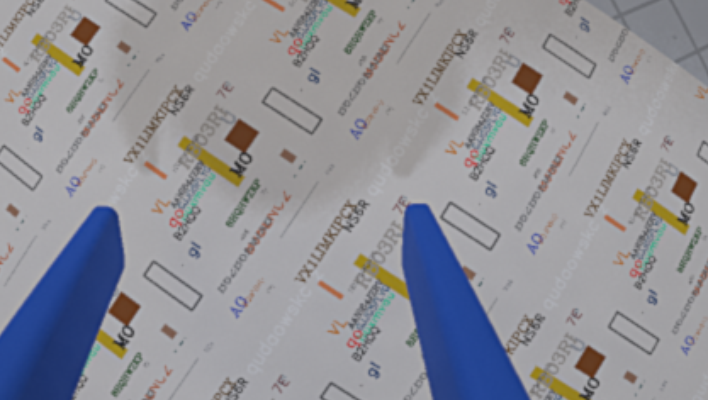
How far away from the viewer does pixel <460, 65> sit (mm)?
The depth of pixel <460, 65> is 180 mm.
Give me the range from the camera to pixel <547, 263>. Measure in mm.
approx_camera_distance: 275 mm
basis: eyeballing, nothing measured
The z-distance from the camera to pixel <547, 263> is 176 mm.
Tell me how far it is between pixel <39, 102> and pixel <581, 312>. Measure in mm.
Going straight from pixel <39, 102> to pixel <581, 312> covers 162 mm.
